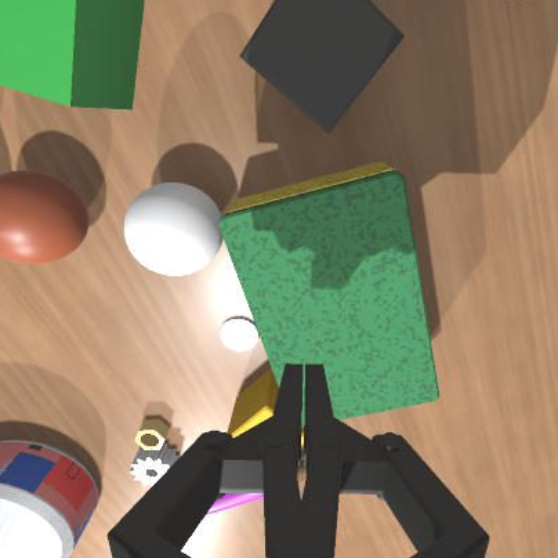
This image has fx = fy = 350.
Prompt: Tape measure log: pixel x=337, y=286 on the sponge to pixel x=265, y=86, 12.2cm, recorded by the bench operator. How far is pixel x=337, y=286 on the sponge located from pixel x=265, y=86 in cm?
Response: 12.2 centimeters.

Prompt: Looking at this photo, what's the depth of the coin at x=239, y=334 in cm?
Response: 27 centimeters.

